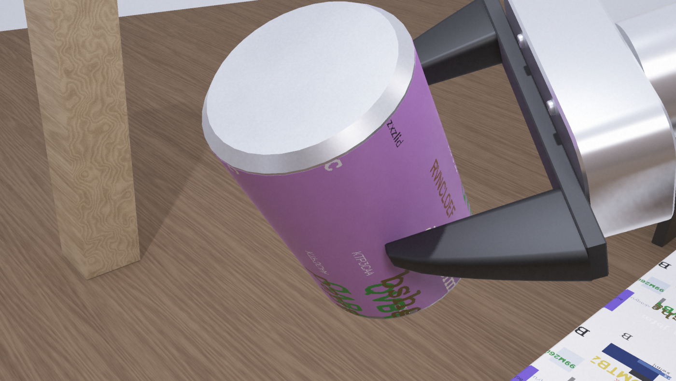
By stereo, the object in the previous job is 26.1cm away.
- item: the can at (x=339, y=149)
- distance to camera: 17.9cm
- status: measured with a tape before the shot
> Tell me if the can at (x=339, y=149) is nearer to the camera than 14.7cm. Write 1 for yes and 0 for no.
0
